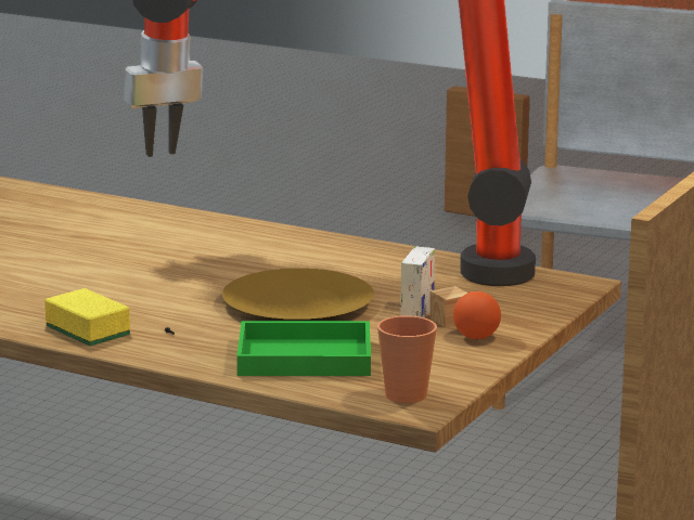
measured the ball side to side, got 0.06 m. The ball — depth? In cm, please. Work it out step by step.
Actual size ≈ 6.0 cm (your figure)
Edge pixels: (453, 315), (500, 315)
Size in the image = 500 - 453 = 47 px
Focal length ≈ 1950 px
Distance = focal length × actual size / size in the image = 1950 × 6.0 / 47 = 248.9 cm
